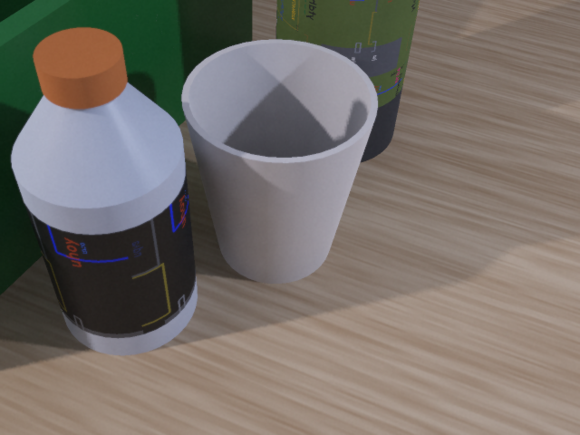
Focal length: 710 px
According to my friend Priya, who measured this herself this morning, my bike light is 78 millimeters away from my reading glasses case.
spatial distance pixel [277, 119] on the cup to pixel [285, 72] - 27 millimeters
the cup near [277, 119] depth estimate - 363 millimeters
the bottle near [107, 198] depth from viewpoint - 255 millimeters
